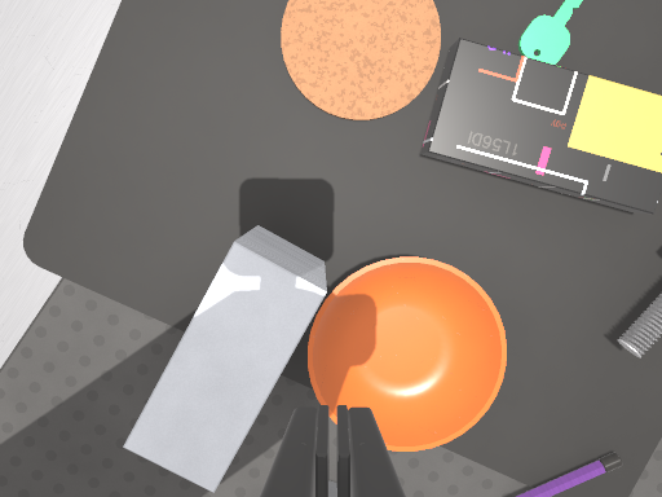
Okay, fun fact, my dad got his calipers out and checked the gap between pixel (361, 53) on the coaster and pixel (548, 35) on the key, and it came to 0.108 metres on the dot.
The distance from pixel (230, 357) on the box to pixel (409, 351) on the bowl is 0.134 metres.
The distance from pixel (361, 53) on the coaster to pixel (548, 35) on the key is 0.108 metres.
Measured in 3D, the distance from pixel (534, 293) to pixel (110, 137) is 0.269 metres.
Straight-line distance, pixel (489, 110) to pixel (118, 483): 0.316 metres.
